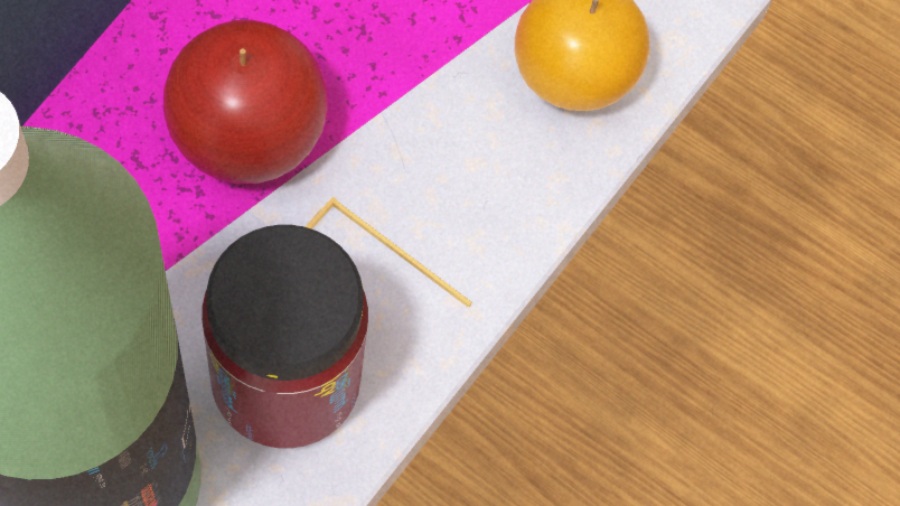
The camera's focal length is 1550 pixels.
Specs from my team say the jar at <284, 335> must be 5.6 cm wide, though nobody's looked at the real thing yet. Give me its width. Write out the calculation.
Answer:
Depth ≈ 60.0 cm
Endpoints: (204, 336), (365, 336)
Size in pixels = 365 - 204 = 161 px
True size = depth · size in pixels / focal length = 60.0 · 161 / 1550 = 6.2 cm
